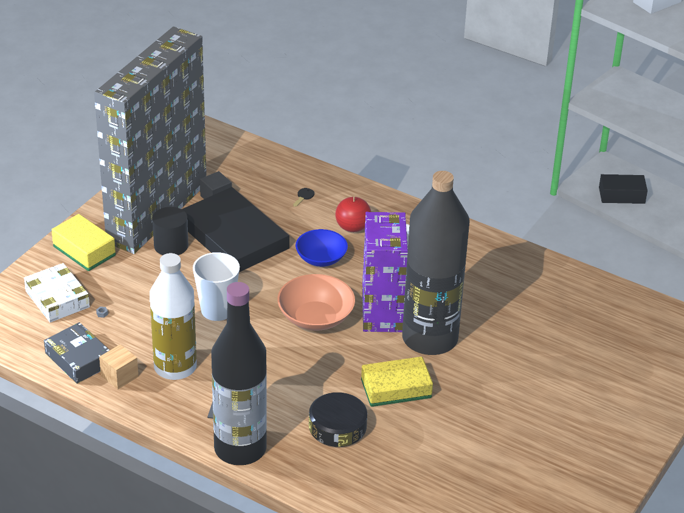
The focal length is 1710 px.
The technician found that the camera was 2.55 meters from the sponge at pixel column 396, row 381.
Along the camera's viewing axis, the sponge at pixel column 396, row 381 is 2.55 meters out.
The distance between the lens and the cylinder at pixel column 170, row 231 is 2.77 meters.
